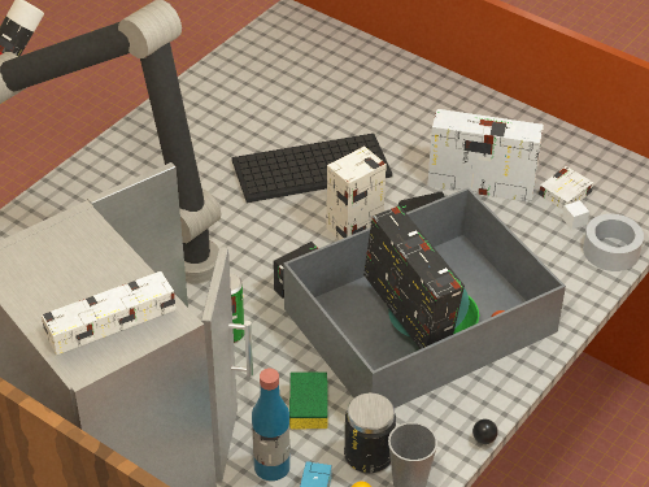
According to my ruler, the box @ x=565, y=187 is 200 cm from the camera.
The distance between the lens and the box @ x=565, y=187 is 200 cm.
